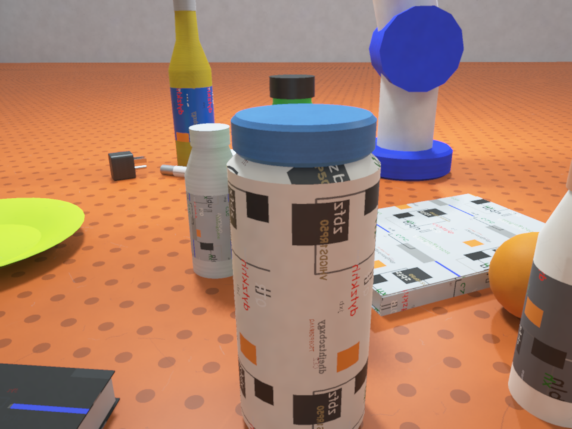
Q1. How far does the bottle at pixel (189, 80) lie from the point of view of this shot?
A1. Its depth is about 632mm.

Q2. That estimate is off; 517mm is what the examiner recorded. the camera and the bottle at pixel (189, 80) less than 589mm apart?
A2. yes

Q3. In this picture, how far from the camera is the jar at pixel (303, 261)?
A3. That's 141mm.

